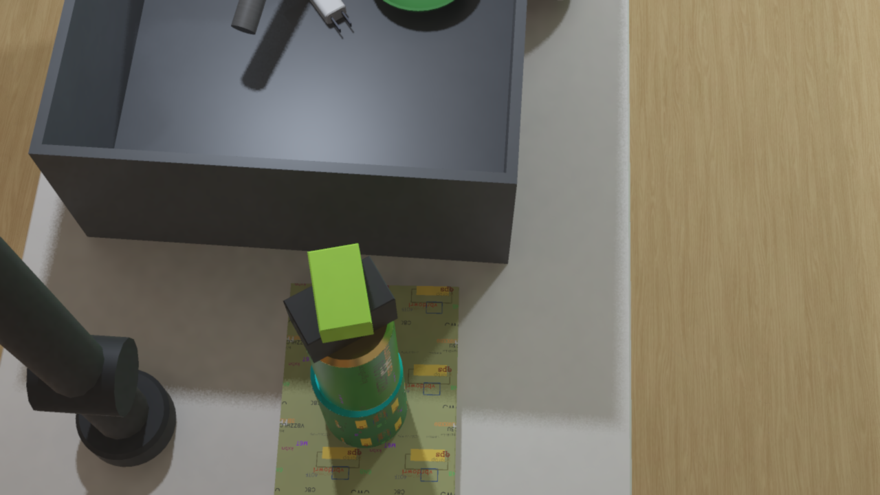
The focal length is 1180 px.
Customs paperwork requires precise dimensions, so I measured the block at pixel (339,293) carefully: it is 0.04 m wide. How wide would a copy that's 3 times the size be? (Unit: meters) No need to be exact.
0.12 m

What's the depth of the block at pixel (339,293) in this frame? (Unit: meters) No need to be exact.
around 0.91 m

